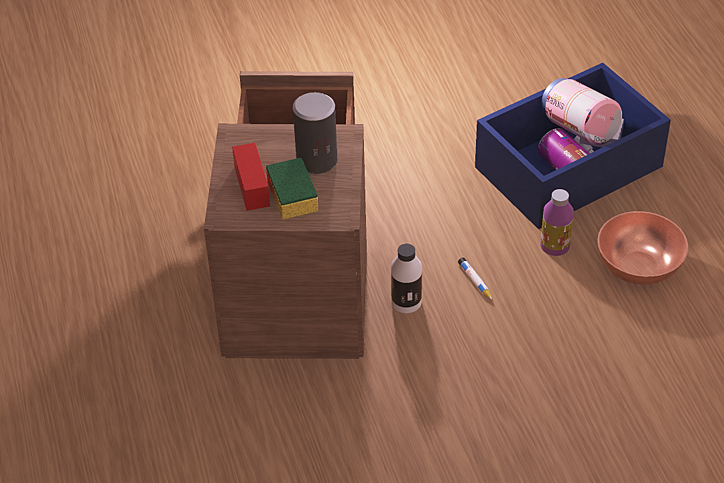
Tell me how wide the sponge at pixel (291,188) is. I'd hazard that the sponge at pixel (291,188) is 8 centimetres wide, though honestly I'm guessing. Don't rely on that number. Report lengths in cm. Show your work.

Depth ≈ 234.9 cm
Edge pixels: (272, 195), (311, 180)
Apparent size = √((311 - 272)² + (195 - 180)²) = 42 px
Focal length ≈ 1510 px
True size = depth · apparent size / focal length = 234.9 · 42 / 1510 = 6.5 cm
